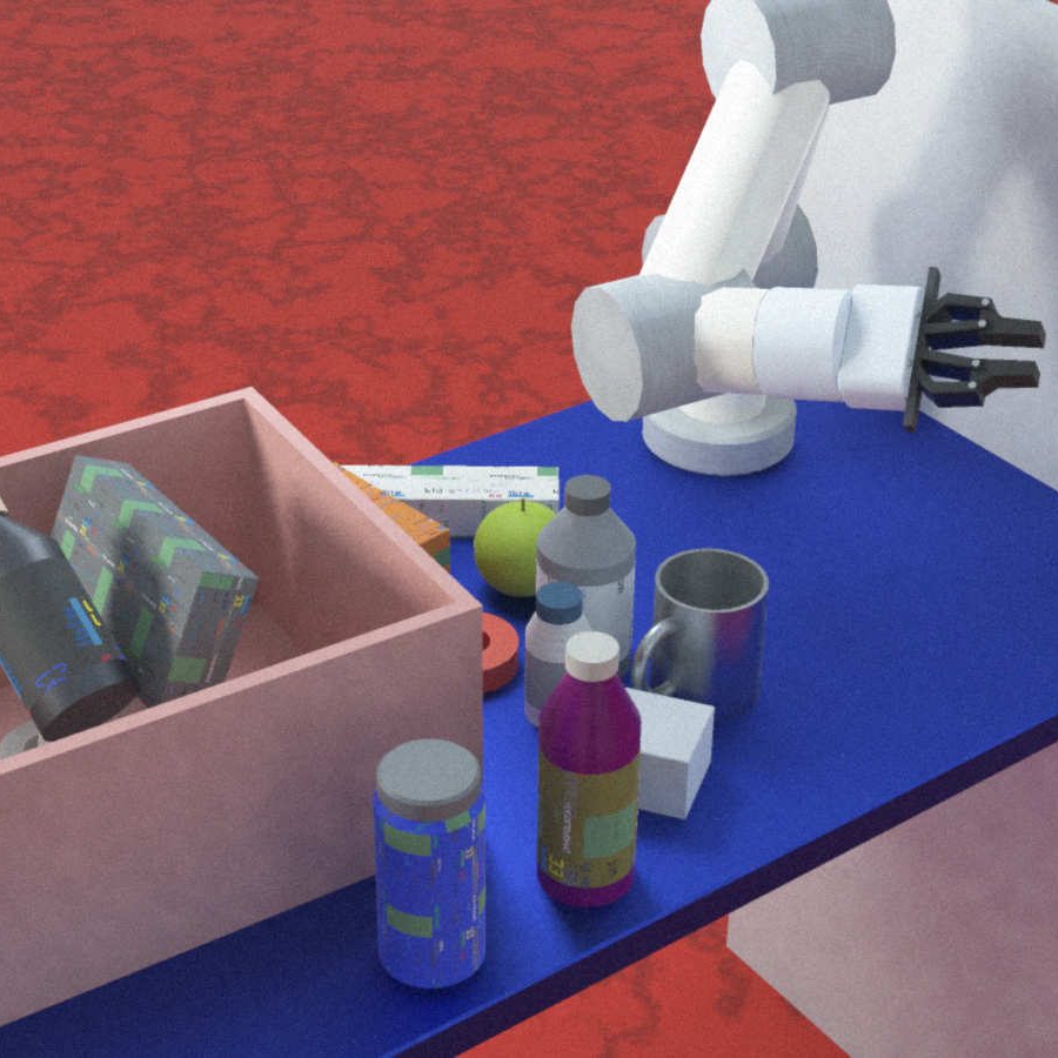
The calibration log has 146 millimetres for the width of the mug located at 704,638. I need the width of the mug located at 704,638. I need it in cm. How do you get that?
Actual size = 14.6 cm (given)
So the width is 14.6 cm.
